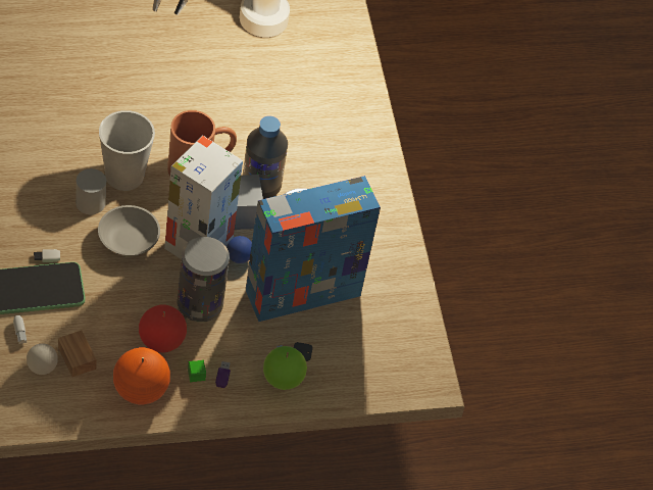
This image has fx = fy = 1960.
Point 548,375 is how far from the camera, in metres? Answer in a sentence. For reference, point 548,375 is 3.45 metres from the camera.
It's 3.45 metres, as stated.
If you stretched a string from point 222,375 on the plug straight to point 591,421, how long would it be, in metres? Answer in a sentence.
I get 1.14 metres.
